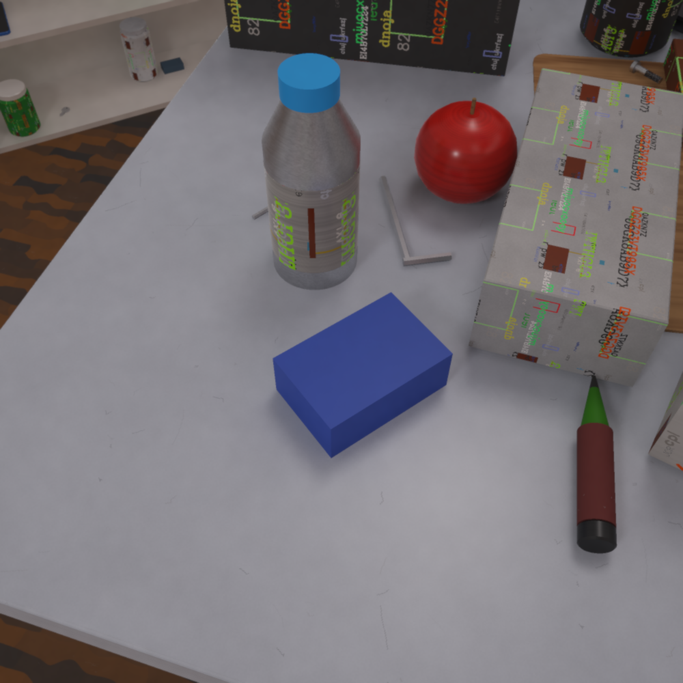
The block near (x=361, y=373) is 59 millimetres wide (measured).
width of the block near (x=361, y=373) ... 59 millimetres.
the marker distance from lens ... 361 millimetres.
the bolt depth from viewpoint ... 580 millimetres.
